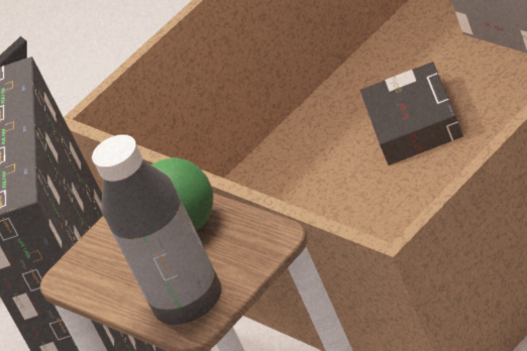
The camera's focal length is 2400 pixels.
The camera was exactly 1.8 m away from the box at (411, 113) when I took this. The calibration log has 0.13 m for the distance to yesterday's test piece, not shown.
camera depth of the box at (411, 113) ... 1.8 m.
